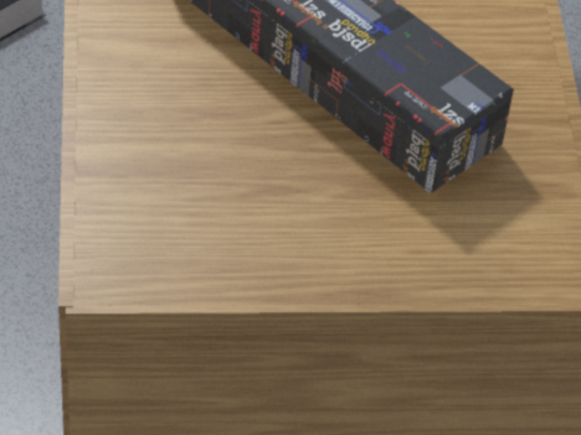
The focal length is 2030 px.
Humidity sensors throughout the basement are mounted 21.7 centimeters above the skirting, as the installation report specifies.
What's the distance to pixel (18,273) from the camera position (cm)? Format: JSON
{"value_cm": 124.7}
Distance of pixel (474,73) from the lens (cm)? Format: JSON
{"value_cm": 88.7}
